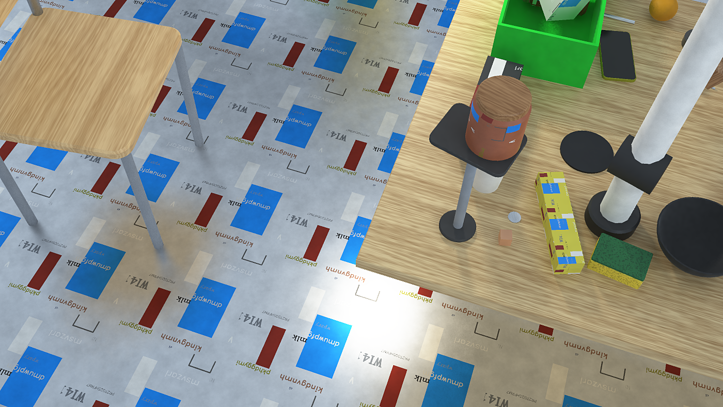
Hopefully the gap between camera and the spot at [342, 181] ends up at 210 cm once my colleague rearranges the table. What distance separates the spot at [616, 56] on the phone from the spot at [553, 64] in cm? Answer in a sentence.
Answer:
A straight line from the spot at [616, 56] on the phone to the spot at [553, 64] would be 17.3 centimeters long.
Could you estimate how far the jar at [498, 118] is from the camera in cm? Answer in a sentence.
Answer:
The camera is separated from the jar at [498, 118] by 109.5 centimeters.
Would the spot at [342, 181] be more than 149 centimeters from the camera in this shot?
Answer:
yes
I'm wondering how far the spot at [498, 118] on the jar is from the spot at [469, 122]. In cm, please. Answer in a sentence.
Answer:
A string stretched from the spot at [498, 118] on the jar to the spot at [469, 122] would measure 7.1 centimeters.
